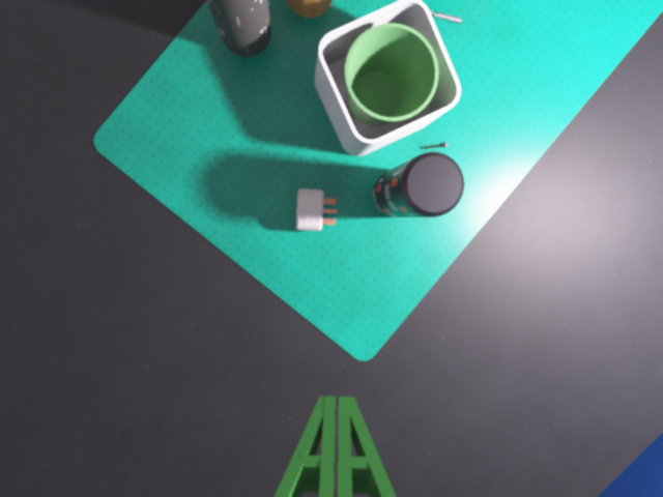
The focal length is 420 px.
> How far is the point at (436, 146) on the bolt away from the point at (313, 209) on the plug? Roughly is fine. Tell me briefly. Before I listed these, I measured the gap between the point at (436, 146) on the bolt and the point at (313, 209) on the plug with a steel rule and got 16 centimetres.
16 centimetres
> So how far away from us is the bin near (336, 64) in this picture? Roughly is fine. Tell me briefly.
46 centimetres from the camera.
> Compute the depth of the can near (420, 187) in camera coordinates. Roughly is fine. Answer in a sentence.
The depth is 34 centimetres.
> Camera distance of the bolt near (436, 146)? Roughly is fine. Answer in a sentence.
That's 47 centimetres.
